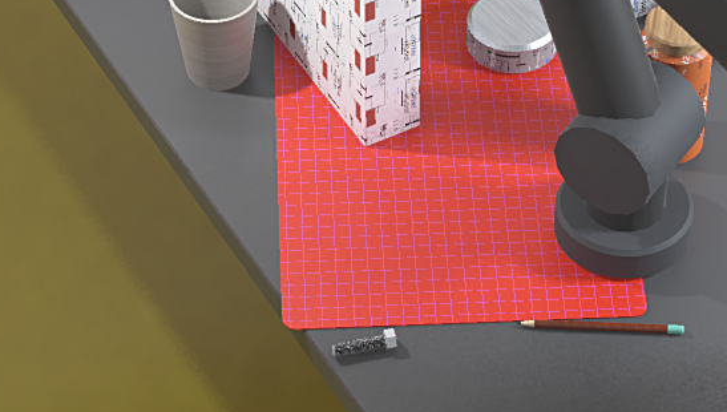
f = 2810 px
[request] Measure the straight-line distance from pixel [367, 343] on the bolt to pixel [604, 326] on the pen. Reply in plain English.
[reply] The distance is about 0.7 feet.
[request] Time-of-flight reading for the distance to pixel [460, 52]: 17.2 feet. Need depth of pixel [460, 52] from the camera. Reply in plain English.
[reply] 17.2 feet, as you mentioned.
